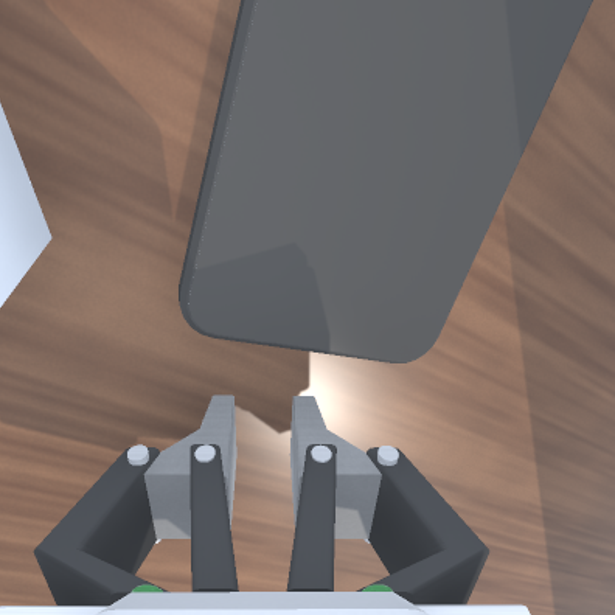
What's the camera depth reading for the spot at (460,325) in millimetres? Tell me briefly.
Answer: Estimated at 139mm.
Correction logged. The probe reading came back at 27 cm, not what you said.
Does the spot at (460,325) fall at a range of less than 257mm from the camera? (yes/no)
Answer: No.
